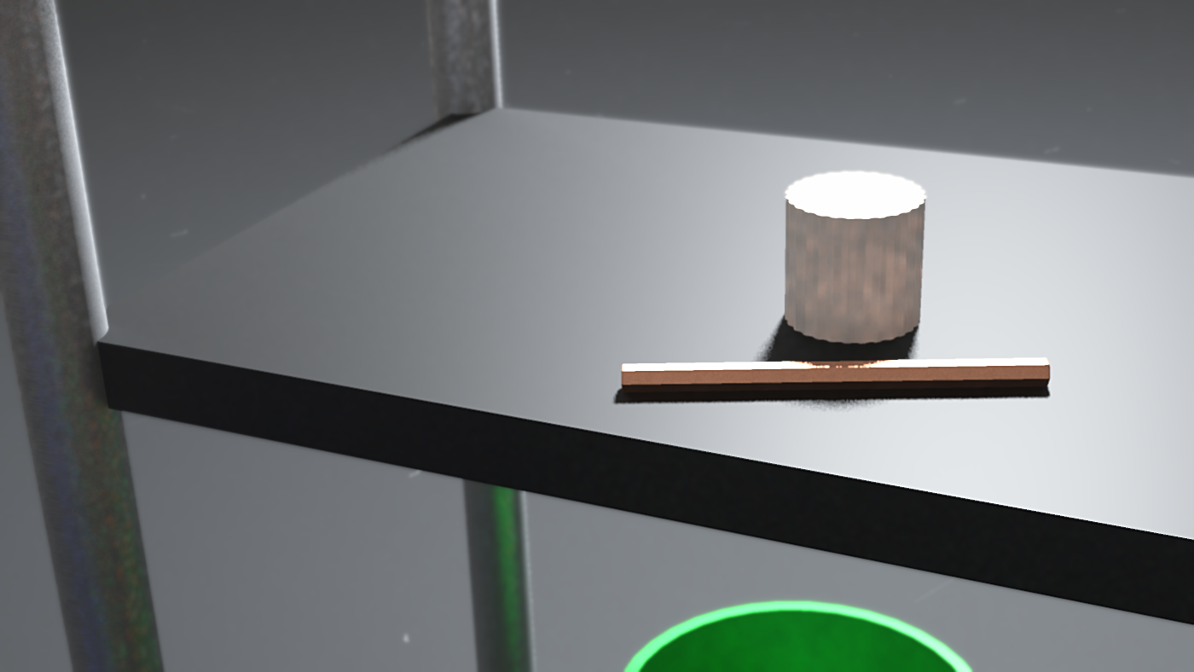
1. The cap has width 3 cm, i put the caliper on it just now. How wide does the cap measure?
3 cm.
